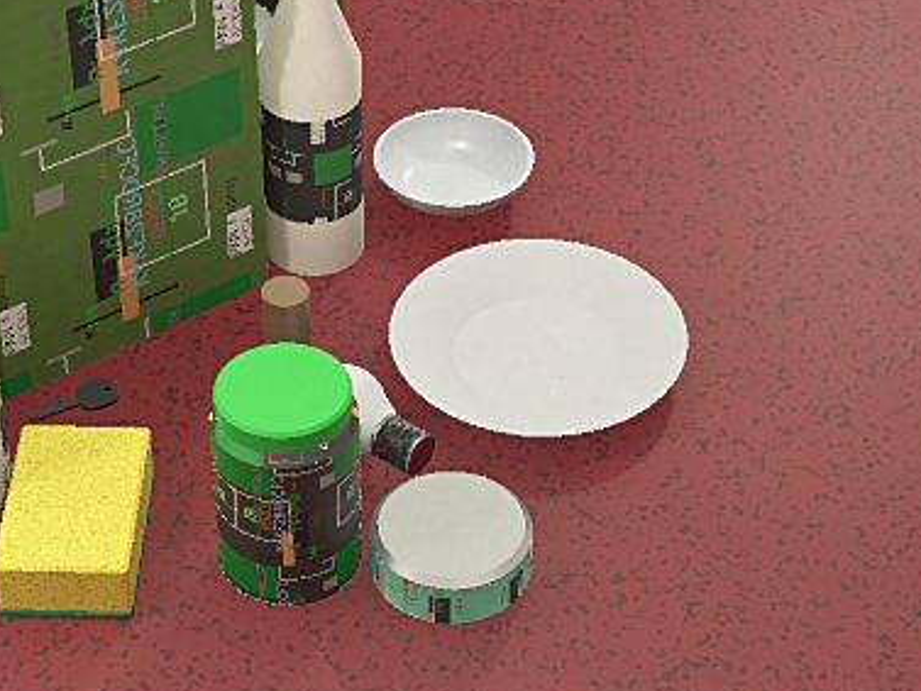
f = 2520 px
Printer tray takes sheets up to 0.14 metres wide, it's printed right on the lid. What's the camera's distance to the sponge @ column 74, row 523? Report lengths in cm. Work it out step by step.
Physical size ~ 7.3 cm
Edge pixels: (4, 521), (146, 525)
Size in the image = sqrt((146 - 4)**2 + (525 - 521)**2) = 142 px
Depth = focal length * physical size / size in the image = 2520 * 7.3 / 142 = 129.5 cm
